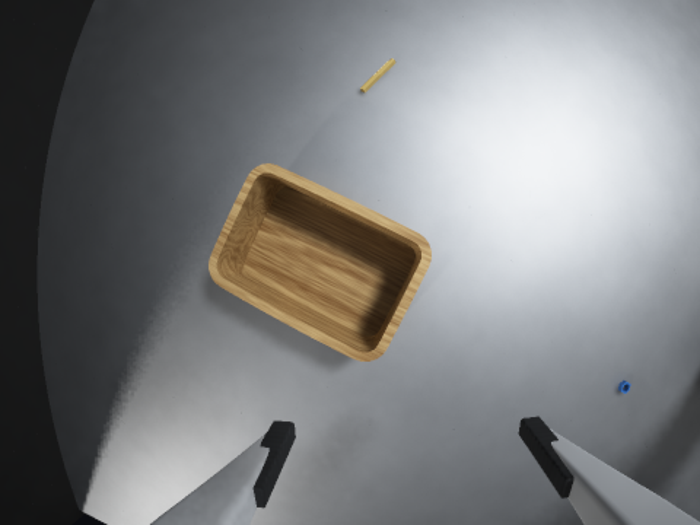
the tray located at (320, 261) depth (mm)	245
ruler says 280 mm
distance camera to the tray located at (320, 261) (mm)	280
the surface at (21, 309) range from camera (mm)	294
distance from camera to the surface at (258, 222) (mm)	277
